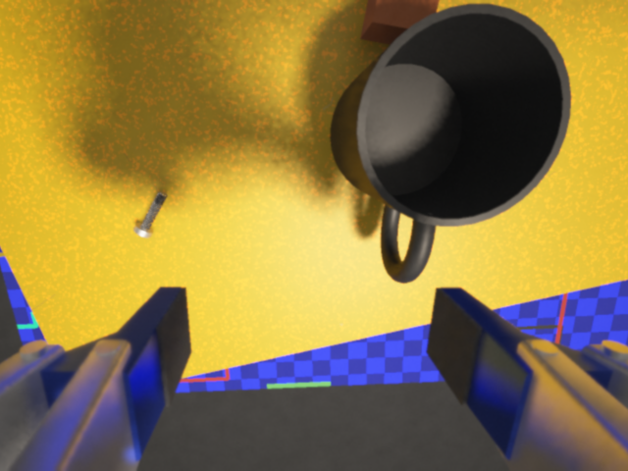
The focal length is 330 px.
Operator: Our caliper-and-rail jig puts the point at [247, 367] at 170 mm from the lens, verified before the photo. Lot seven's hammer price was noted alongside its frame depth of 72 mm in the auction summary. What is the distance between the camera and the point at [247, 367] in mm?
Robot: 170 mm
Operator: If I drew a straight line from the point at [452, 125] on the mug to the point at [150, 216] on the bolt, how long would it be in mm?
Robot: 135 mm
